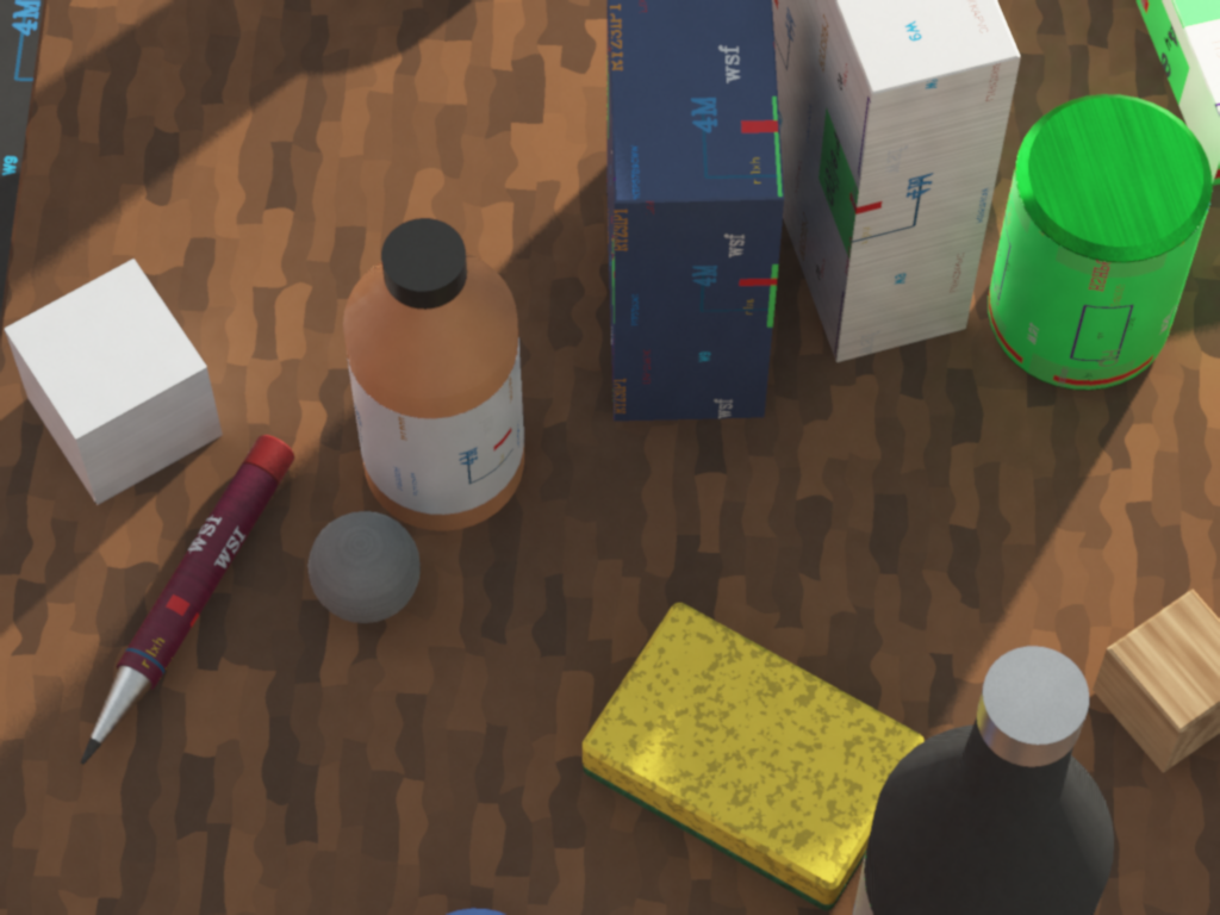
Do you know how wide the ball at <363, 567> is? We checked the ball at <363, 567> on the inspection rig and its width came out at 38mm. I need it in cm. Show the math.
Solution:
Actual size = 3.8 cm, as given
There's nothing to calculate: the width is 3.8 cm.
